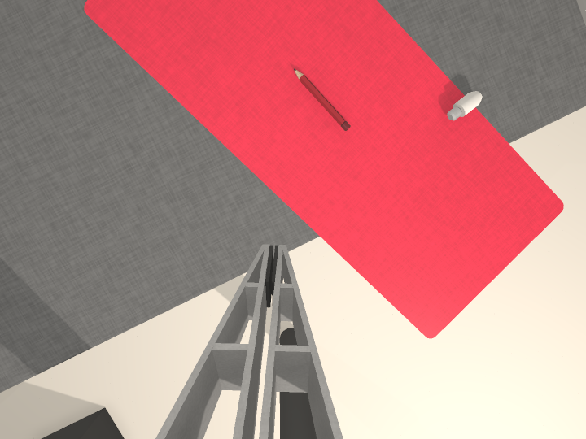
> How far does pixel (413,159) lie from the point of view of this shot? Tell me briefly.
It's roughly 41.8 centimeters from the lens.
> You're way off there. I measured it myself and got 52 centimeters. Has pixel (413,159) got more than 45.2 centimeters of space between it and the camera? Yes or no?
Yes.
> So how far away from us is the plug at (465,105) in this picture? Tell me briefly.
49 centimeters from the camera.
